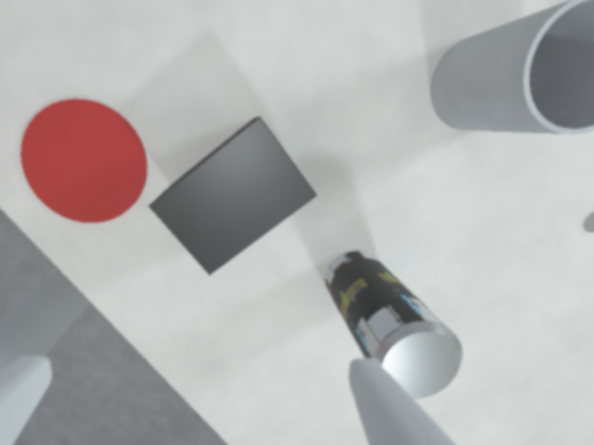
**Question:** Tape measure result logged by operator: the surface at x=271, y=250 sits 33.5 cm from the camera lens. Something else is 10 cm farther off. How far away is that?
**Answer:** It works out to 43.5 cm.

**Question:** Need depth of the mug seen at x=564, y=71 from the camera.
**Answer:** Depth: 28.5 cm.

